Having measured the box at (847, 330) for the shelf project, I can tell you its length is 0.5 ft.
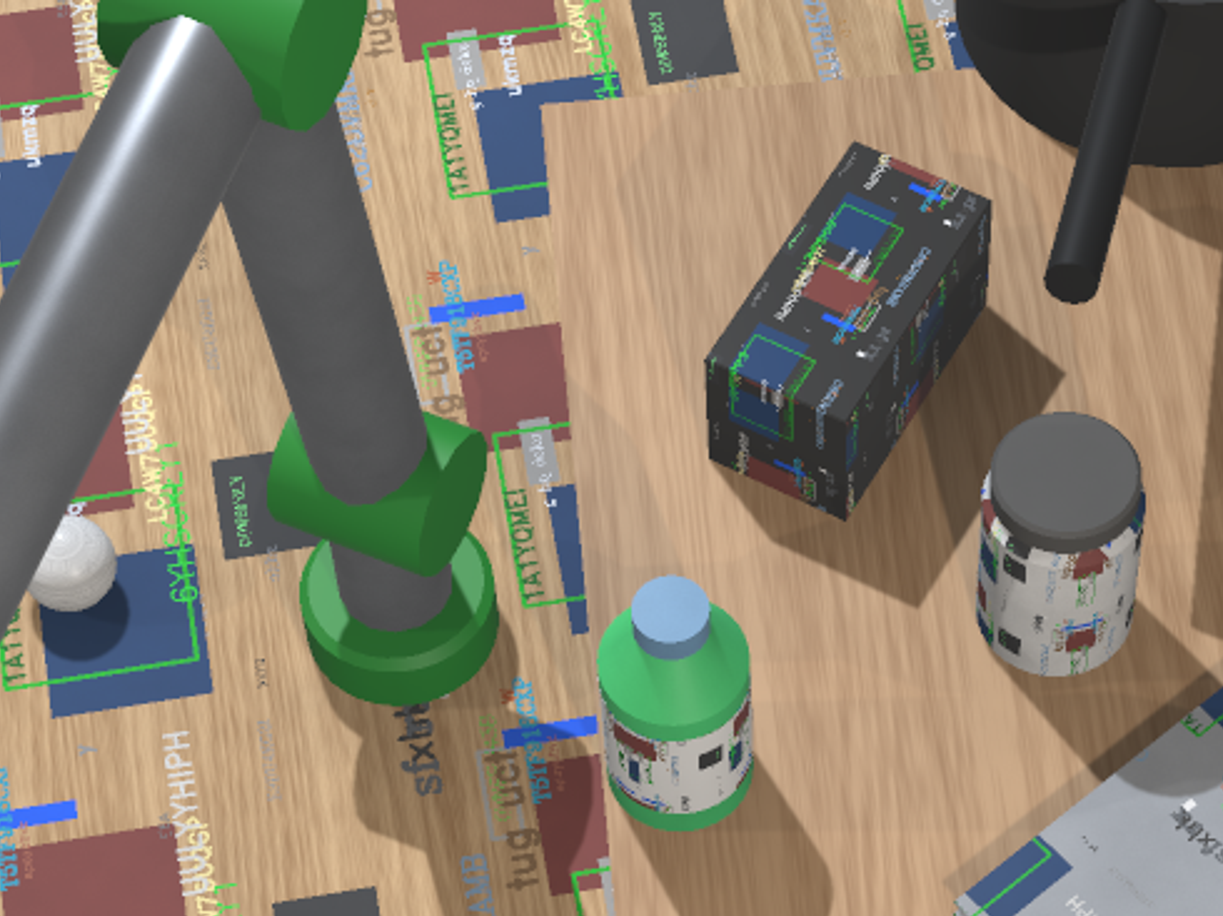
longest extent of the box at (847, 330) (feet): 0.5
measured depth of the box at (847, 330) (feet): 5.8
